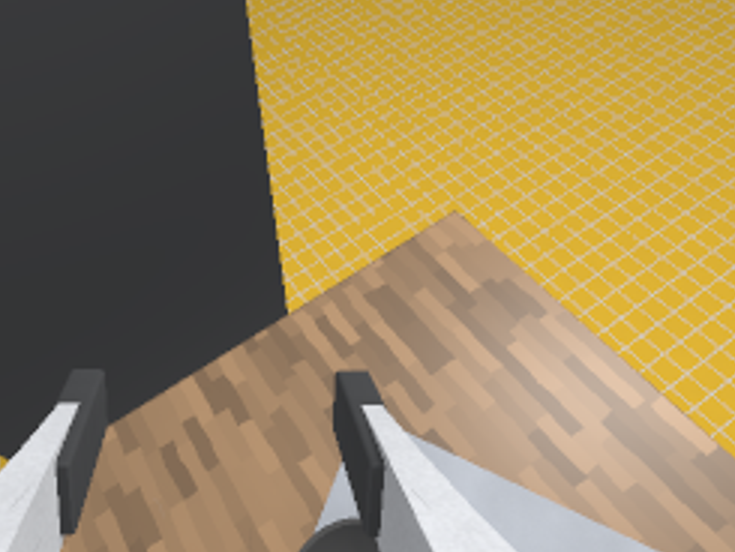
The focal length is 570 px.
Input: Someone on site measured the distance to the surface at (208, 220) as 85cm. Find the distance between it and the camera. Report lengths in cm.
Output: 85cm.
